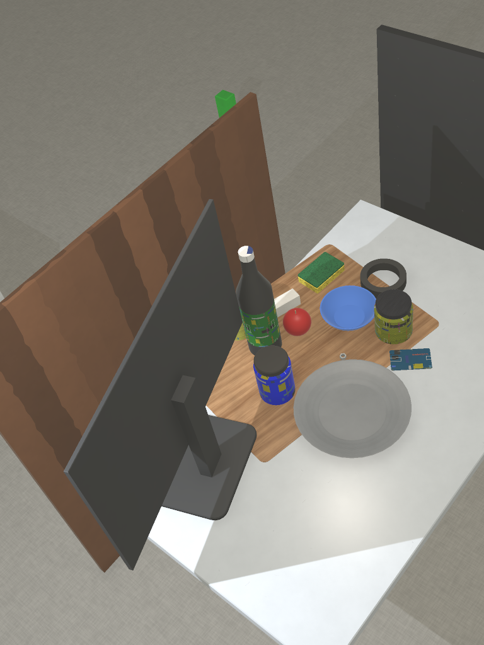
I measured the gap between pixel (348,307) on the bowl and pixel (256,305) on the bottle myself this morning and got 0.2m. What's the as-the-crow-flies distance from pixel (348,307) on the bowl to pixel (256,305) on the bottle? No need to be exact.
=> 0.2m
